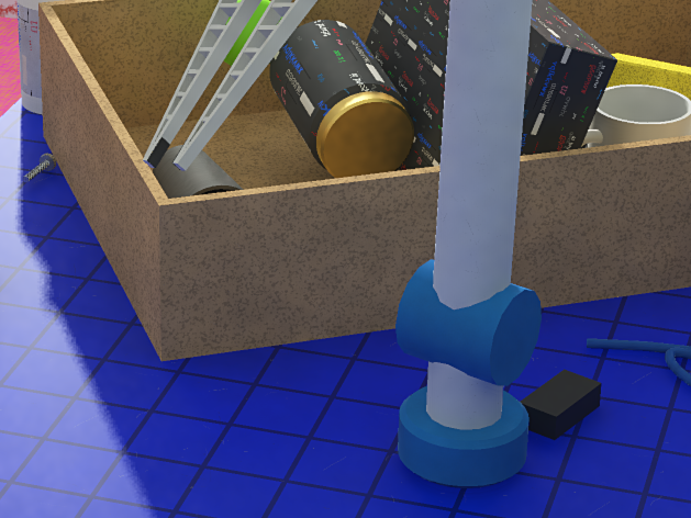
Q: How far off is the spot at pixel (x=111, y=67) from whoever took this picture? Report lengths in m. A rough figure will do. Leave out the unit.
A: 1.9
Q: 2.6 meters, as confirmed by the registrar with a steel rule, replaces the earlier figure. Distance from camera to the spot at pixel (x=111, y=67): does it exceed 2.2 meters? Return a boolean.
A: True
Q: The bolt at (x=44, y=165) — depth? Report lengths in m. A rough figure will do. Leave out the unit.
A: 2.5
